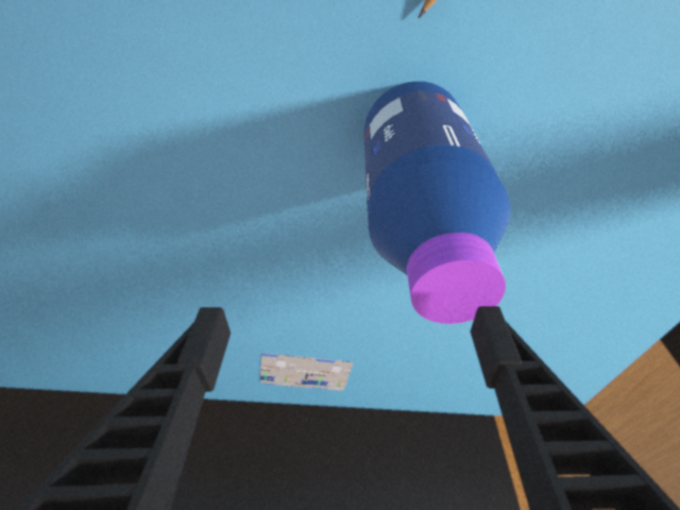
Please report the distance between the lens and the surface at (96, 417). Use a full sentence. Along the camera's viewing axis, the surface at (96, 417) is 570 millimetres out.
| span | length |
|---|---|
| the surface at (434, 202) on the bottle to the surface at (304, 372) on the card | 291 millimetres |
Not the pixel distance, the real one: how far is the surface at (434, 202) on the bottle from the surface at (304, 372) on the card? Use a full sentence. The direct distance between the surface at (434, 202) on the bottle and the surface at (304, 372) on the card works out to 291 millimetres.
